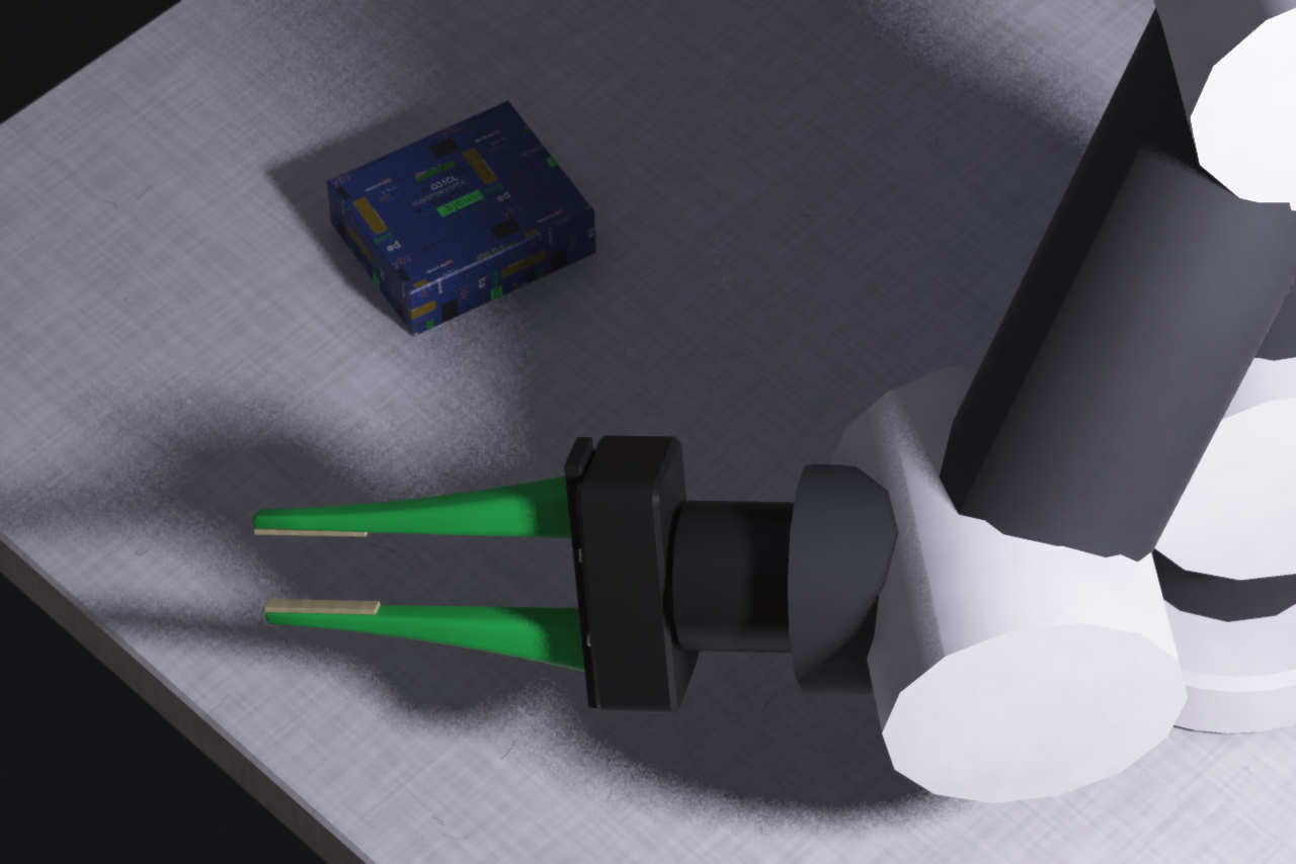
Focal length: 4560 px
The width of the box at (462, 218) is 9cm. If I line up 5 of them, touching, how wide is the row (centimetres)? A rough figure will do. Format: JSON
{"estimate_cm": 45}
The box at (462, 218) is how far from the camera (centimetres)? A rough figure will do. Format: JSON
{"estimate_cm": 184}
